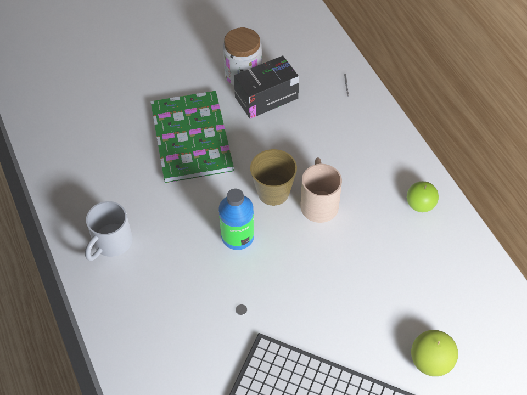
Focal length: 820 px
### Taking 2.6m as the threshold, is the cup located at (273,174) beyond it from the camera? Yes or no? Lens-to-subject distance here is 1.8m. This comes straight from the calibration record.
No

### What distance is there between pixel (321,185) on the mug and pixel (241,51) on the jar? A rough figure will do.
Straight line: 0.4m.

